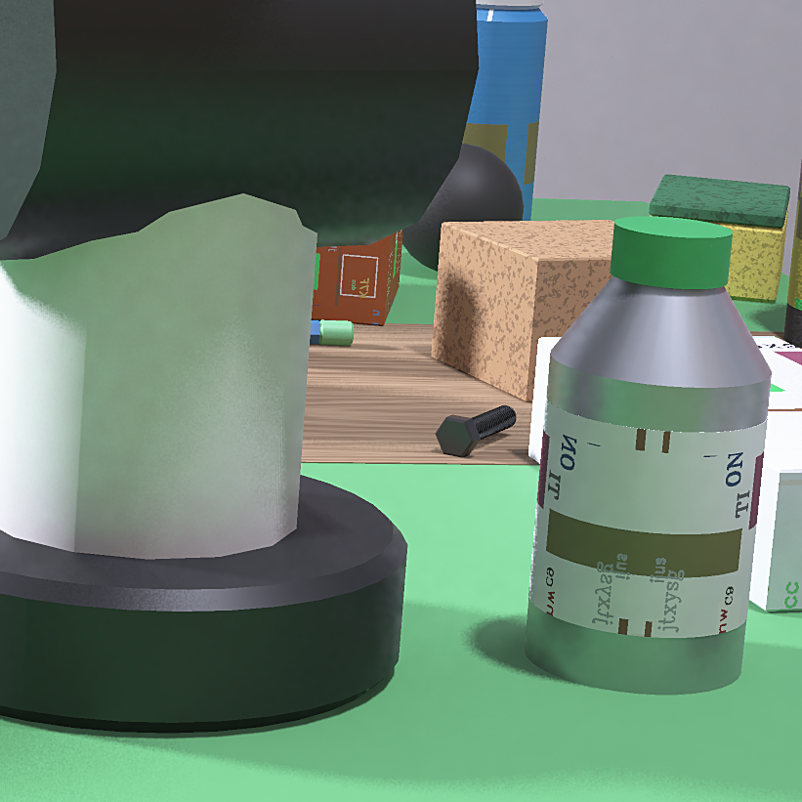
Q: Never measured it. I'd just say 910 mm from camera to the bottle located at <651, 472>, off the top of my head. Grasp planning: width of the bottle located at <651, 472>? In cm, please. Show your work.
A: Distance from the camera ≈ 76.5 cm
Endpoints: (541, 444), (762, 465)
Apparent size = sqrt((762 - 541)^2 + (465 - 444)^2) = 222 px
Focal length ≈ 3010 px
Actual size = distance from the camera * apparent size / focal length = 76.5 * 222 / 3010 = 5.6 cm
